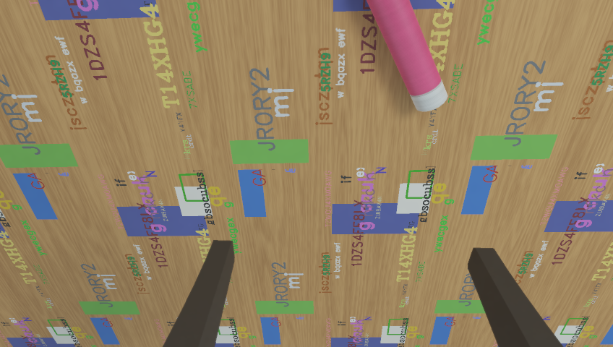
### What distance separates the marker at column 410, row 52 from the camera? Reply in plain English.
It's about 19 cm away.

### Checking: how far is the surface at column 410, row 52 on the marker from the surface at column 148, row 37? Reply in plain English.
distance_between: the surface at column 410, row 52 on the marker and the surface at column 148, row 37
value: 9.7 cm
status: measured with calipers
It comes to 9.7 cm.

